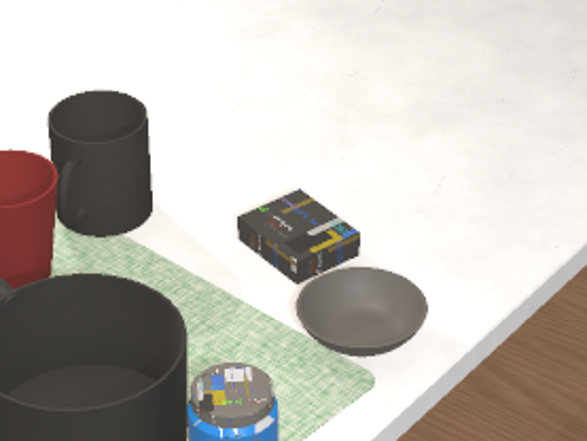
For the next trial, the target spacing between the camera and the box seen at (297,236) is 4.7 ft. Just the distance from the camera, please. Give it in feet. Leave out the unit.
5.7
